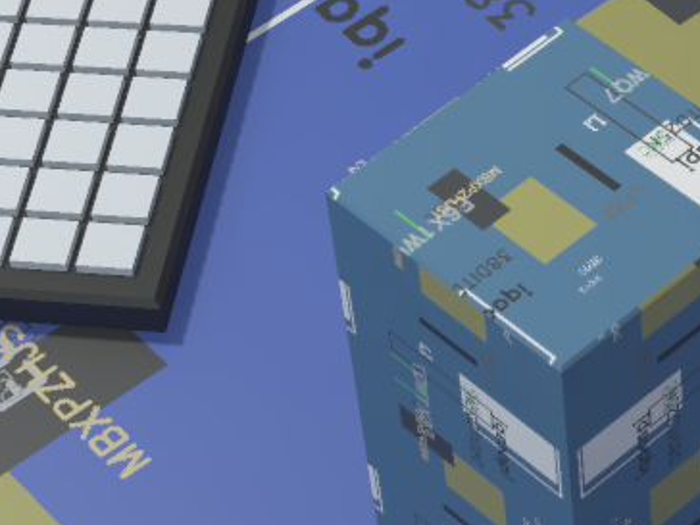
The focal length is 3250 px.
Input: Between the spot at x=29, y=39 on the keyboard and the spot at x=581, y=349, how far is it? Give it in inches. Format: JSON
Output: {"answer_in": 14.7}
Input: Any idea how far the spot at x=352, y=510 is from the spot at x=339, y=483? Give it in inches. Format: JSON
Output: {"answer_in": 0.4}
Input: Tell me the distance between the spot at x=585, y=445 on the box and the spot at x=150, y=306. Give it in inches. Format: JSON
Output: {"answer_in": 10.7}
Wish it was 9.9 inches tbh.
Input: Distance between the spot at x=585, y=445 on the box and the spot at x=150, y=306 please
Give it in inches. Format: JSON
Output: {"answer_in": 10.7}
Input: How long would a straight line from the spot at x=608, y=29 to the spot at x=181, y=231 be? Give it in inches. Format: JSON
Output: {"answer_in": 5.8}
